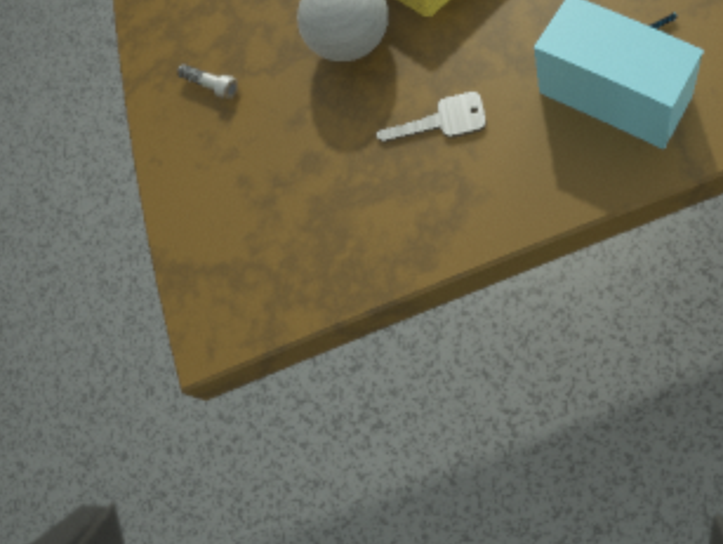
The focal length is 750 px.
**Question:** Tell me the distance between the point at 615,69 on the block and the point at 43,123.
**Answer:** 149.3 centimetres

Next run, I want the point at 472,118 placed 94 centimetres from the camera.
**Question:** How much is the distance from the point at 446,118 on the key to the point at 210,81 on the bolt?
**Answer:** 13.5 centimetres

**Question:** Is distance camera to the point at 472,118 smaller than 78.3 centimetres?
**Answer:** yes

